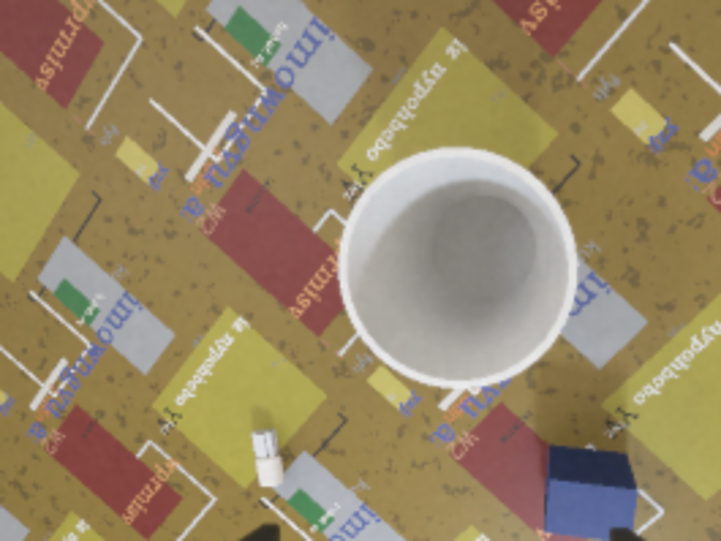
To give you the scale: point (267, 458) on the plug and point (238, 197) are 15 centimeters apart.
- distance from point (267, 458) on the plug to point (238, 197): 15 centimeters
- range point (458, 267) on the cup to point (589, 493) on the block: 13 centimeters
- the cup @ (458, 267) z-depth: 31 centimeters
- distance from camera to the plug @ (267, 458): 35 centimeters
